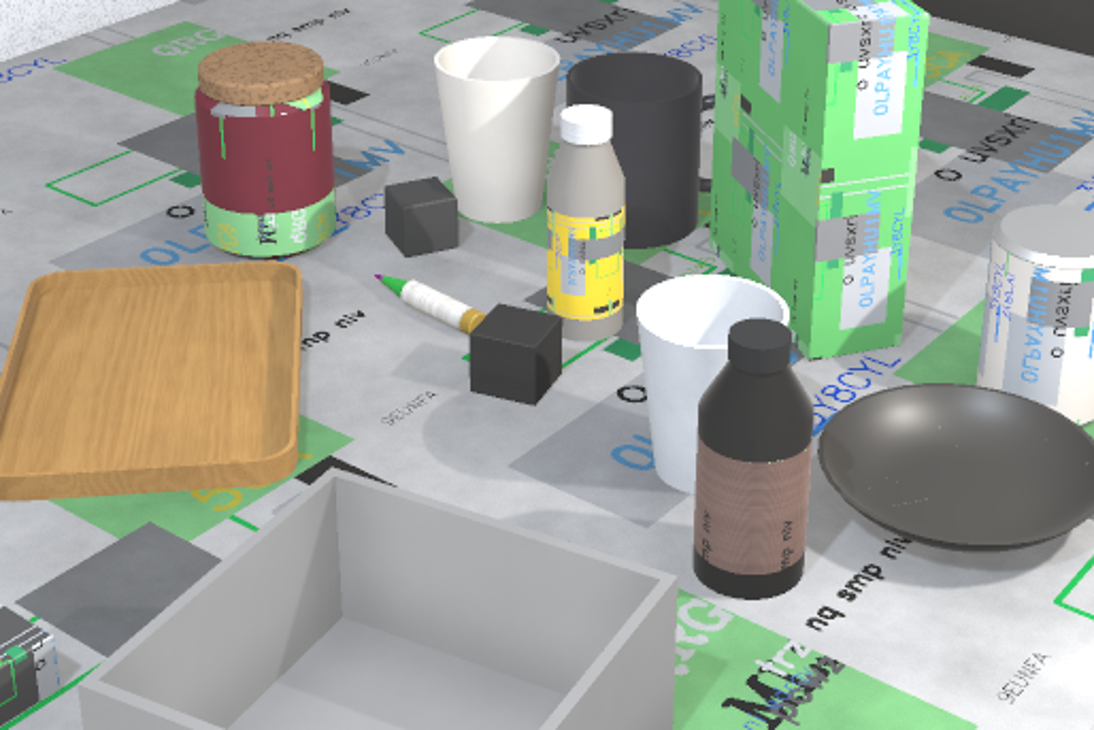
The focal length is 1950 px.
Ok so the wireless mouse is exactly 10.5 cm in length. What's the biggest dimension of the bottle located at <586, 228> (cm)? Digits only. 14.6
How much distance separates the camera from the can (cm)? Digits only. 105.9
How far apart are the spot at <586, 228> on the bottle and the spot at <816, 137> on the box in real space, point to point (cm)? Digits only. 14.7
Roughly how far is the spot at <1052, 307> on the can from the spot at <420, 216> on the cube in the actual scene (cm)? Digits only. 42.2
